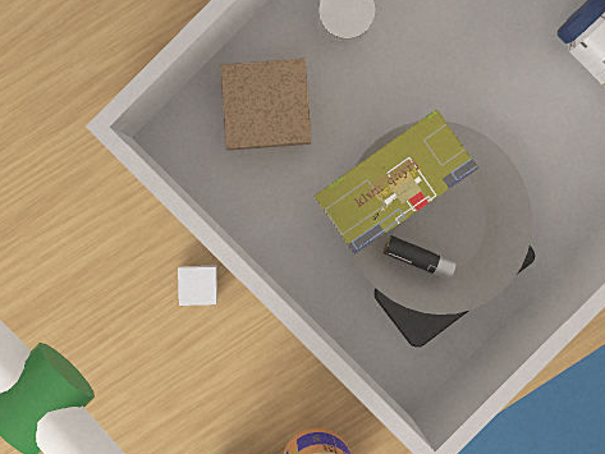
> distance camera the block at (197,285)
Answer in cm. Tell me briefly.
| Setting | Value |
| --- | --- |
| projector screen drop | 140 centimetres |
Maybe 112 centimetres.
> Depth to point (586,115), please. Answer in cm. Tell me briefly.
Estimated at 116 centimetres.
